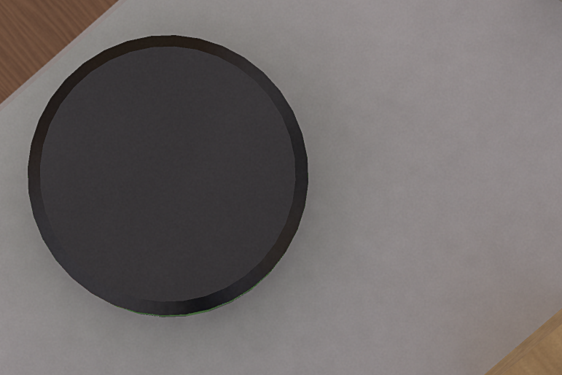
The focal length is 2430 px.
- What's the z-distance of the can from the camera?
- 731mm
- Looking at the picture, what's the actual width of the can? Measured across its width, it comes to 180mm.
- 180mm
